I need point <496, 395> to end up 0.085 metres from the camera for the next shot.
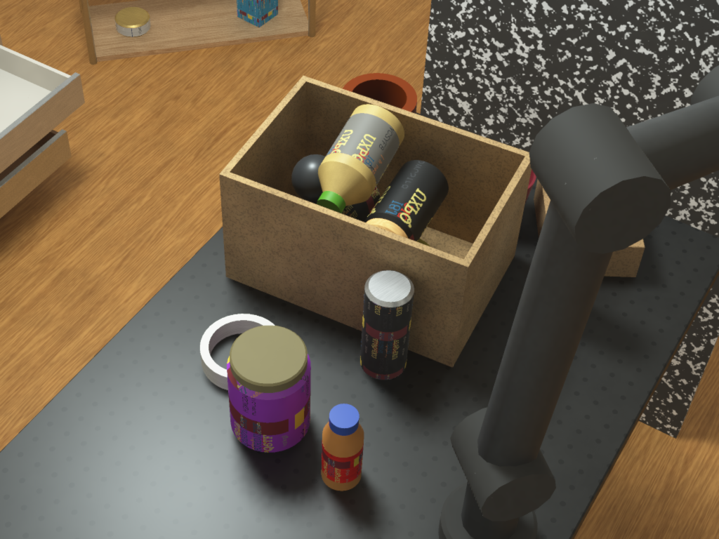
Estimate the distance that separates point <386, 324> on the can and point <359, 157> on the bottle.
0.195 metres
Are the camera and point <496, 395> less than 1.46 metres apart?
Yep
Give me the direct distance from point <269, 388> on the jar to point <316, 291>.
0.218 metres
